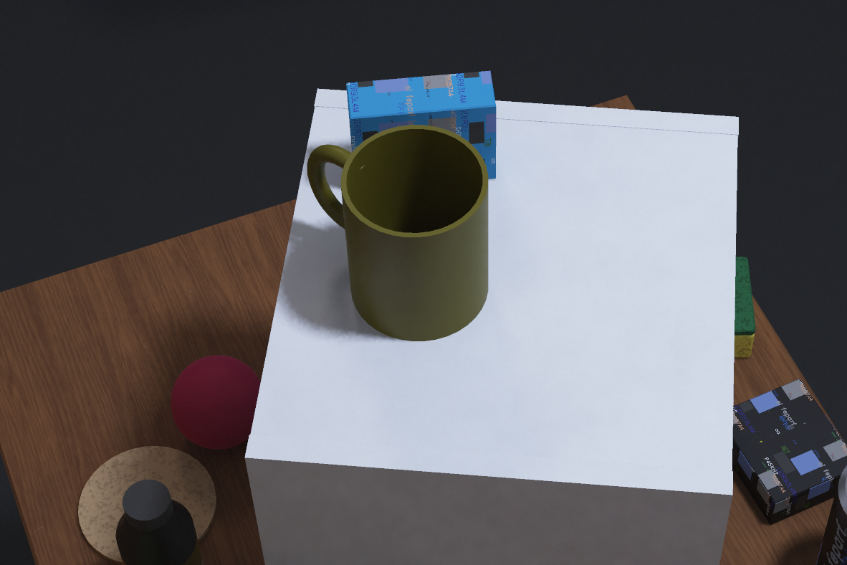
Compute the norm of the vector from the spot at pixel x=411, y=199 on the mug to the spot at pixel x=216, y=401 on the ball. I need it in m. around 0.31 m
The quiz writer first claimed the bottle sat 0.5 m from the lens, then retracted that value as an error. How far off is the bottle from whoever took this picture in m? around 1.21 m
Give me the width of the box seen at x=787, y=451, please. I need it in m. around 0.08 m
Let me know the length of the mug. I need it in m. around 0.12 m
